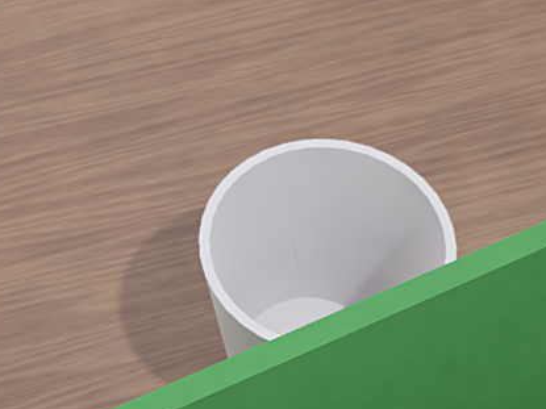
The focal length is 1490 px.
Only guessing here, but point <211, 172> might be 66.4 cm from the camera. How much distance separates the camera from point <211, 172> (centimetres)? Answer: 55.4
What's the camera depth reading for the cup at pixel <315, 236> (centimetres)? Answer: 49.8
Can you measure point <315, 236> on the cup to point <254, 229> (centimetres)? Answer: 2.5
